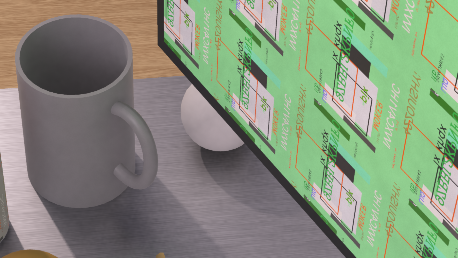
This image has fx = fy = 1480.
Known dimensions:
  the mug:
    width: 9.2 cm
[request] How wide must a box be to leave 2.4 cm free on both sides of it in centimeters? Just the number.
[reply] 14
